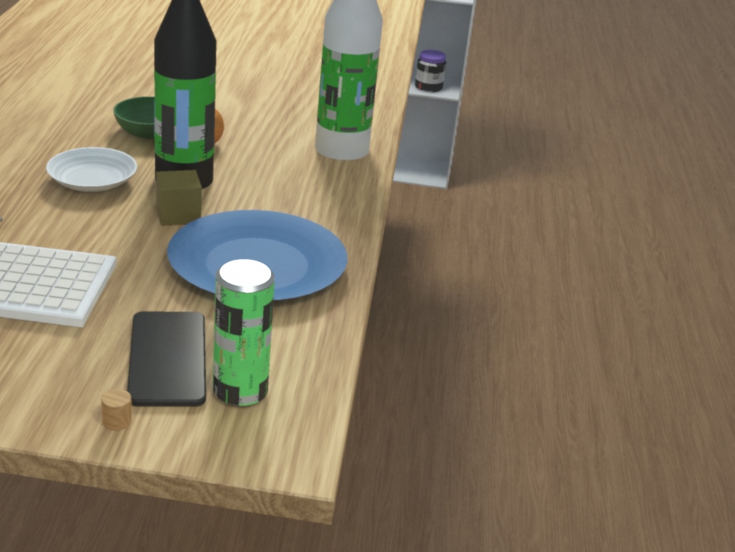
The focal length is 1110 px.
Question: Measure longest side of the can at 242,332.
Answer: 14 cm.

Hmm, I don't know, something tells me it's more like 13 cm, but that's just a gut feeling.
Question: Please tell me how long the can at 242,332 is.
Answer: 14 cm.

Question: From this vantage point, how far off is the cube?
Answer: 132 cm.

